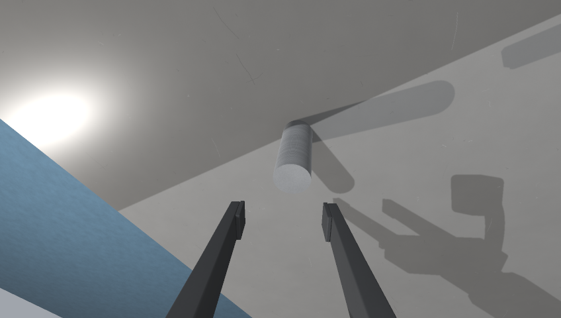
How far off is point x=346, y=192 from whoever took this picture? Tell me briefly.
I'd estimate 27 cm.
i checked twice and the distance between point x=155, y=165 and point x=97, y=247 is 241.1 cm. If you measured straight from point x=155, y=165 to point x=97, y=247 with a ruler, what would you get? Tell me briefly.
I'll go with the given 241.1 cm.
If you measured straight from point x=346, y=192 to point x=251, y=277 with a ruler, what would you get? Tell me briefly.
I get 24.1 cm.
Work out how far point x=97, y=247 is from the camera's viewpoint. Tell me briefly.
The depth is 207.6 cm.
